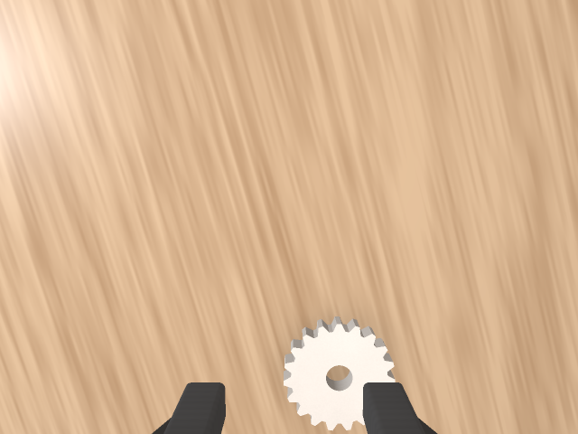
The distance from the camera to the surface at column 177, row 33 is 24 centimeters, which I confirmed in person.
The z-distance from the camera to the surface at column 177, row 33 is 24 centimeters.
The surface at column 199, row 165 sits 24.8 centimeters from the camera.
